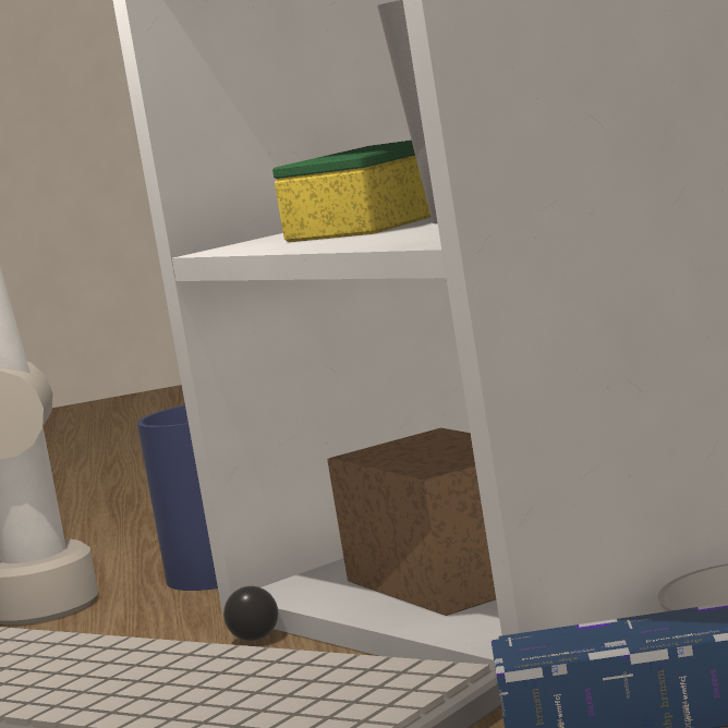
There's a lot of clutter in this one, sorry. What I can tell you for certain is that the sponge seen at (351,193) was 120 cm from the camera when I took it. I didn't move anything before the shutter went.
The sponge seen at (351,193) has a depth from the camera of 120 cm.
